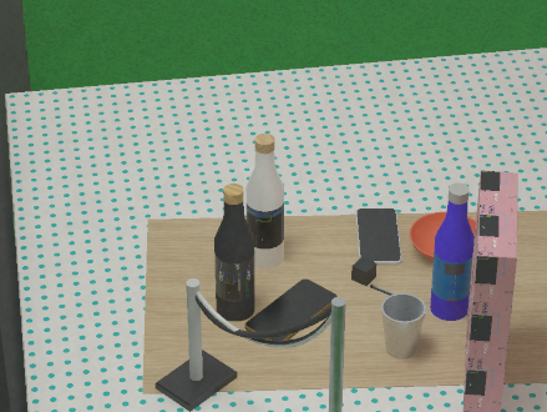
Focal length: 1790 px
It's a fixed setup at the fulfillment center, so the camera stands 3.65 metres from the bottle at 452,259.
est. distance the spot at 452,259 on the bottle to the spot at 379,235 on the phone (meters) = 0.34
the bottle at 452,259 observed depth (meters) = 3.65
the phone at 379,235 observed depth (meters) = 3.96
